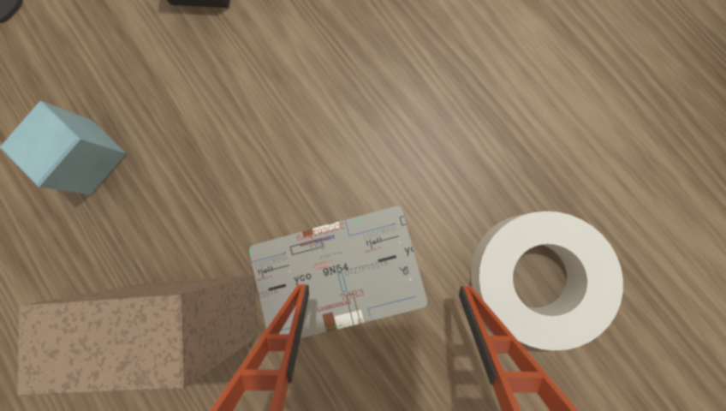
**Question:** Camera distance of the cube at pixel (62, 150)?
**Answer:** Roughly 17.1 centimetres from the viewpoint.

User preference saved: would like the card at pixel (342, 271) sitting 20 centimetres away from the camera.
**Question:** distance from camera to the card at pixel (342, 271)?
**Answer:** Somewhere near 18.2 centimetres.

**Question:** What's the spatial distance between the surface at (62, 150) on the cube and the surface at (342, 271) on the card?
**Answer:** roughly 15.1 centimetres

